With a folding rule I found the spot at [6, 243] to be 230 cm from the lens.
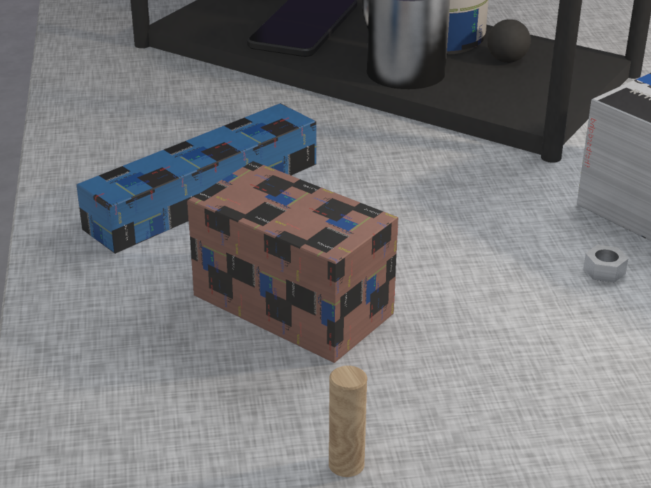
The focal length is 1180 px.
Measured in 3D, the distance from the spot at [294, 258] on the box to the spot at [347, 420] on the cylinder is 12.5 cm.
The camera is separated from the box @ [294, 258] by 71.4 cm.
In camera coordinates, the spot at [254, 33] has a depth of 110.4 cm.
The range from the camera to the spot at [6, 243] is 230 cm.
